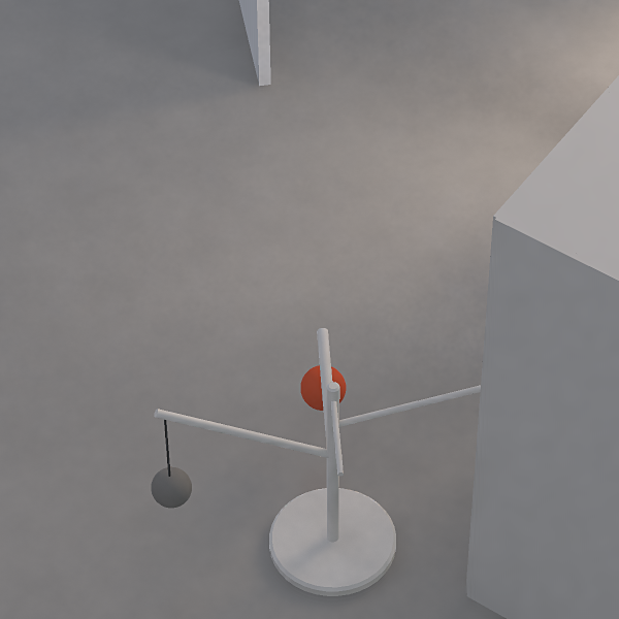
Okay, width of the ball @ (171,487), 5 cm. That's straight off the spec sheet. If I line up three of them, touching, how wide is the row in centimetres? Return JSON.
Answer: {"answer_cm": 15}
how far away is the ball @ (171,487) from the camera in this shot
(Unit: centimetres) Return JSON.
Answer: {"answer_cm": 310}
